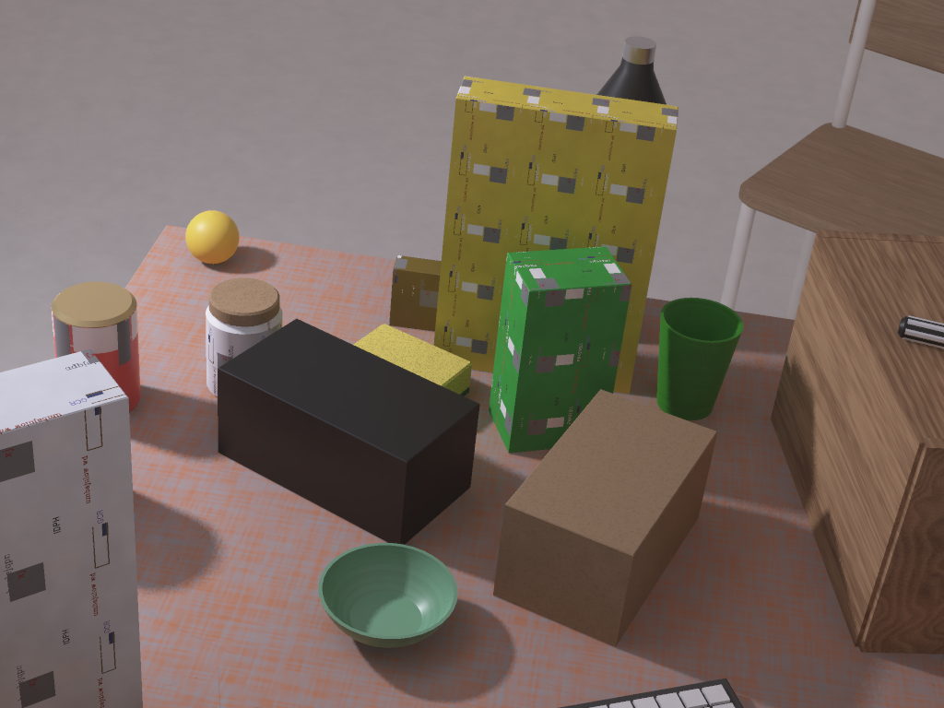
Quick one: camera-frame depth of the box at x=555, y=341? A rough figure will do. 134 cm
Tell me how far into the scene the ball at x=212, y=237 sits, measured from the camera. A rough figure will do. 159 cm
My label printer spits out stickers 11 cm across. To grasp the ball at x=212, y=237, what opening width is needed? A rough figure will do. 5 cm
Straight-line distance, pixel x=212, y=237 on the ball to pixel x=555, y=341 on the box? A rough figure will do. 44 cm
